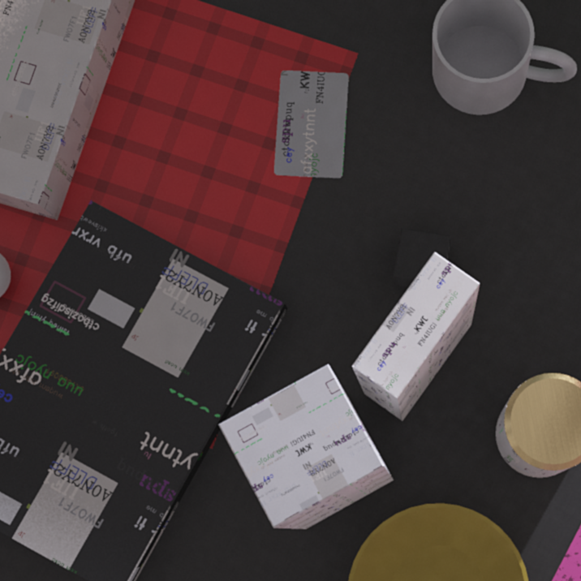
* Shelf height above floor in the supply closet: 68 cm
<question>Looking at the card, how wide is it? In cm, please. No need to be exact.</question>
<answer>5</answer>
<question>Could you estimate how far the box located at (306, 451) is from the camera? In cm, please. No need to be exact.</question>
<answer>80</answer>
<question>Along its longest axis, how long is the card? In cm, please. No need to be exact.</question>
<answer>8</answer>
